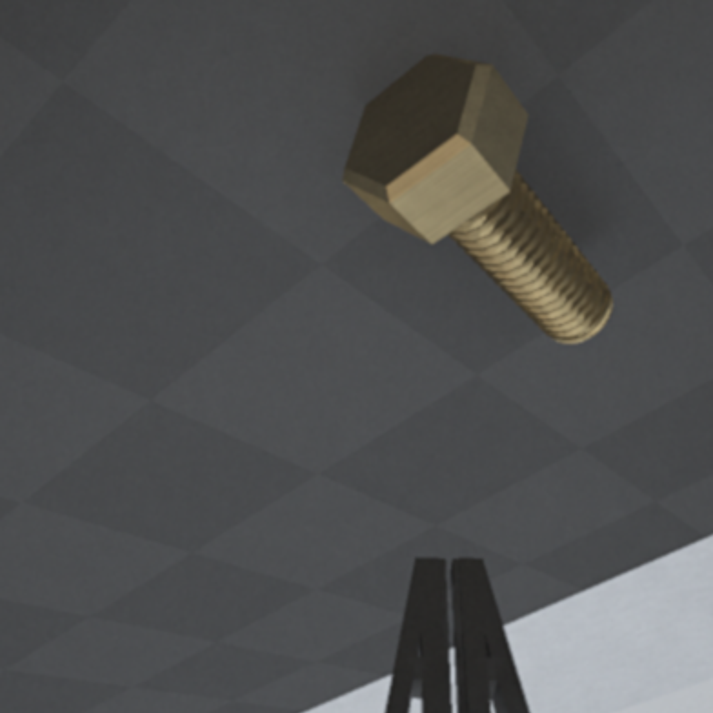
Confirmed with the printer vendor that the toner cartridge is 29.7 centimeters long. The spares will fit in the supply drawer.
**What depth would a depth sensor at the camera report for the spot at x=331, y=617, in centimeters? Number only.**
29.3

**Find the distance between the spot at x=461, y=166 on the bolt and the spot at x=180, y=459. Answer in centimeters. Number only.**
12.1

